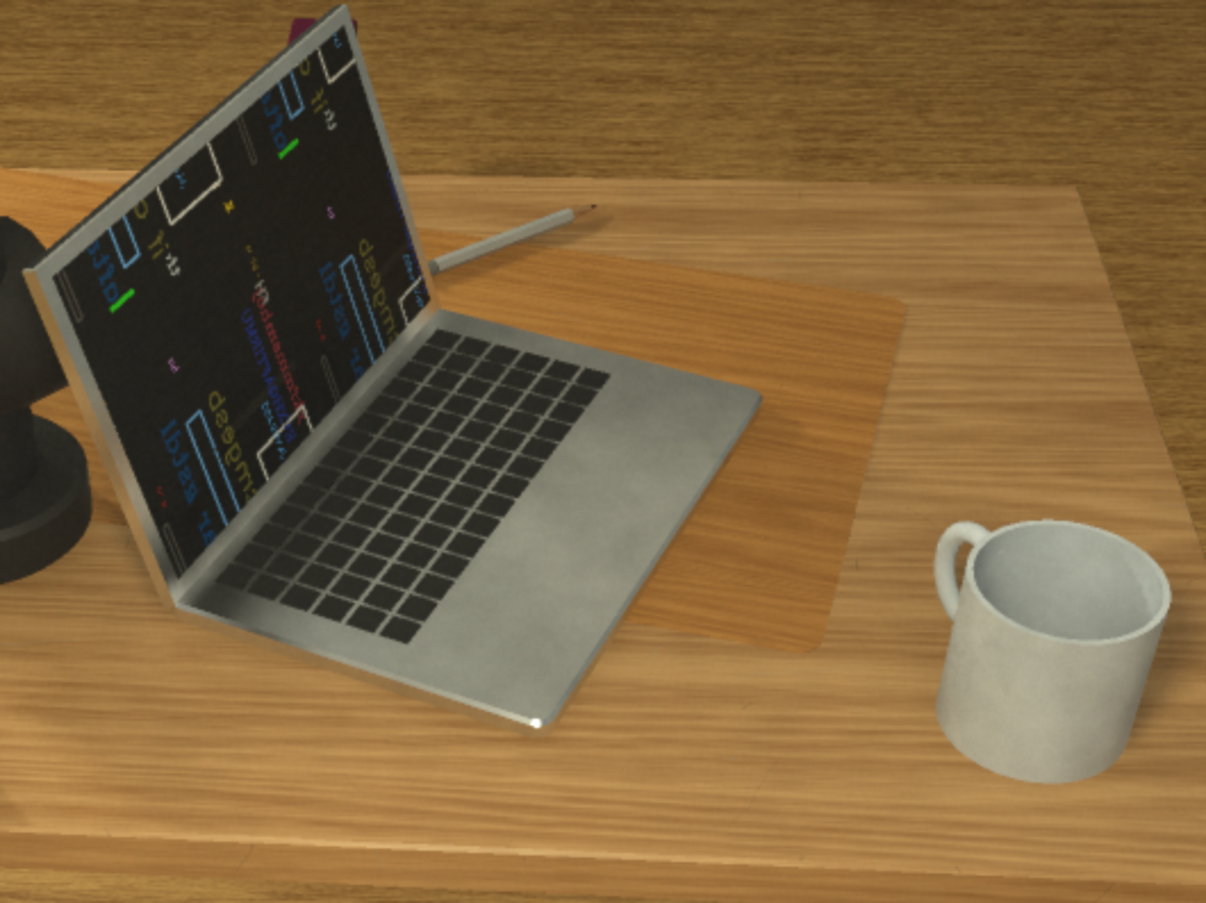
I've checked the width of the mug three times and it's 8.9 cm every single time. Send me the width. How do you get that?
True span = 8.9 cm (given)
So the width is 8.9 cm.
